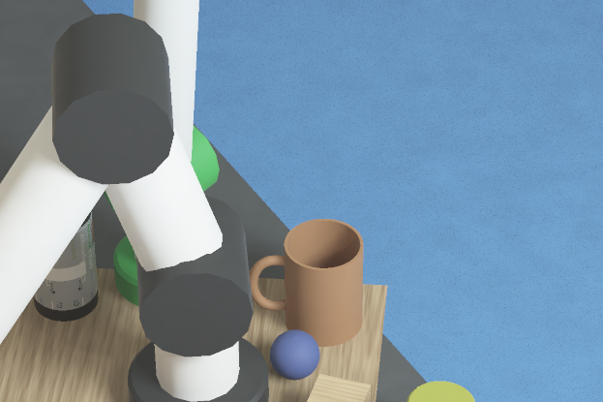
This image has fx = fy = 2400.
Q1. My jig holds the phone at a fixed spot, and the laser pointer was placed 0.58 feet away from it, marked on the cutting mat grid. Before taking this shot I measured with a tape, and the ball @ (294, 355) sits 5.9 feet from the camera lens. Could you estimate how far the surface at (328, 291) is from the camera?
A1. 6 feet

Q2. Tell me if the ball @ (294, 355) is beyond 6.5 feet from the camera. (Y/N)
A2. N

